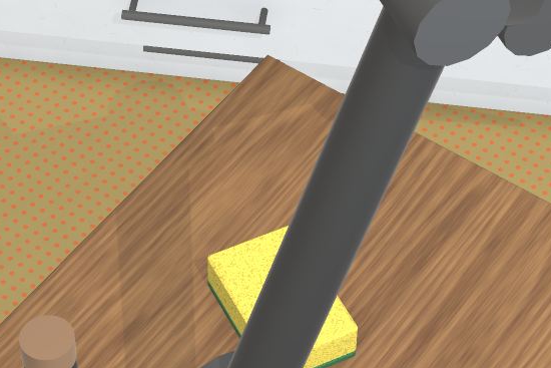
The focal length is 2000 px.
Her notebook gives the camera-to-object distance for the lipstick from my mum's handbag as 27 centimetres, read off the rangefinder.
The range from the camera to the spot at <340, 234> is 108.9 centimetres.
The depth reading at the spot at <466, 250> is 151.2 centimetres.
